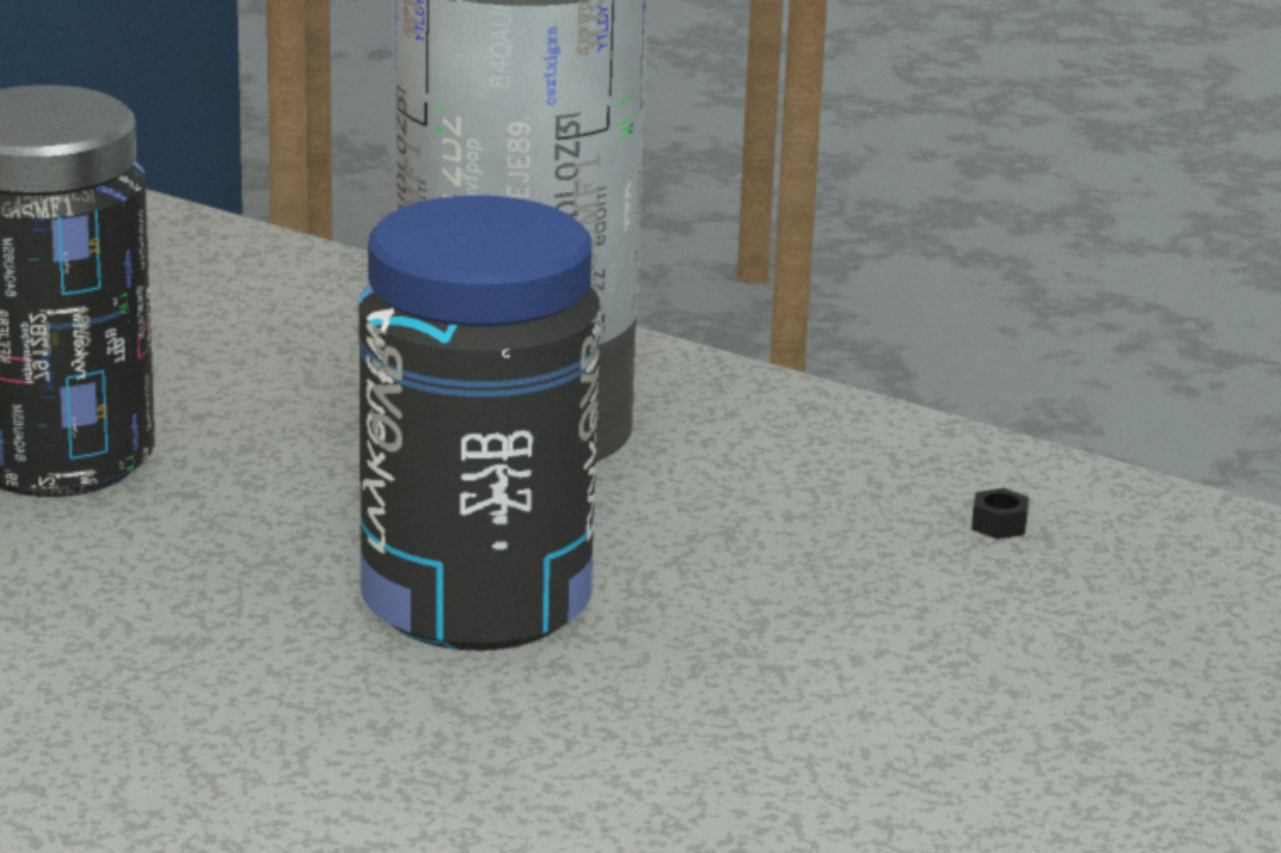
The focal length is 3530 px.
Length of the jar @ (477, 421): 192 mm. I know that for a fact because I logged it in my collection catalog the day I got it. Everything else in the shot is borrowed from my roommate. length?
The overall length of the jar @ (477, 421) works out to 192 mm.
